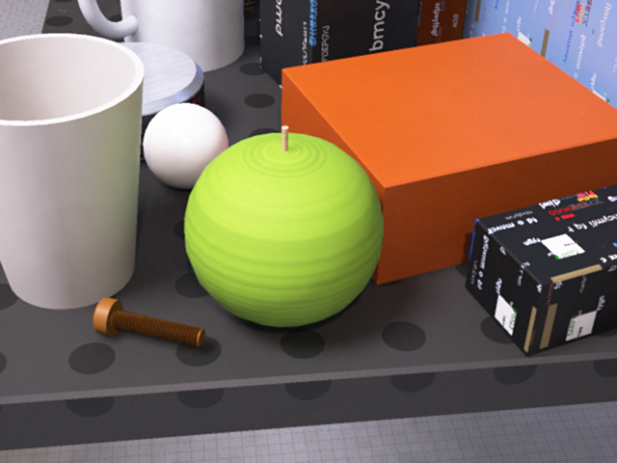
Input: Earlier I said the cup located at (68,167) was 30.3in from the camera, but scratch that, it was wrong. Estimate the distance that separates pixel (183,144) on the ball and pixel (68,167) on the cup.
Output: 4.1in
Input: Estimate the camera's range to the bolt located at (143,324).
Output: 15in
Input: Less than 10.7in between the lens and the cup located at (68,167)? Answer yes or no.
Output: No
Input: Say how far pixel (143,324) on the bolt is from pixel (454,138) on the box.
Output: 6.3in
